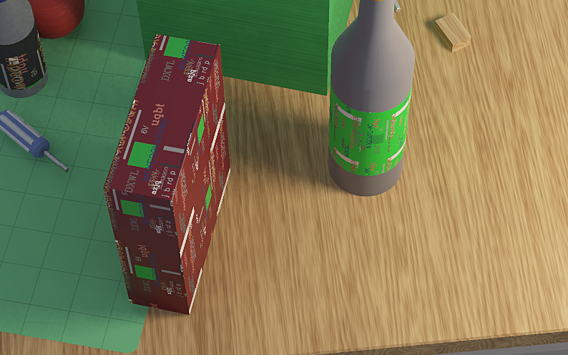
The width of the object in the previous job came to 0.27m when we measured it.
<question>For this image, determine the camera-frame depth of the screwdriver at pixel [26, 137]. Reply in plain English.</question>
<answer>Estimated at 1.41m.</answer>
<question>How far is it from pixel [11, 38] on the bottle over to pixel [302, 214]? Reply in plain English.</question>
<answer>It's about 0.34m.</answer>
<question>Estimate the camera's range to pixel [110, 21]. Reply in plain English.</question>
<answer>Somewhere near 1.52m.</answer>
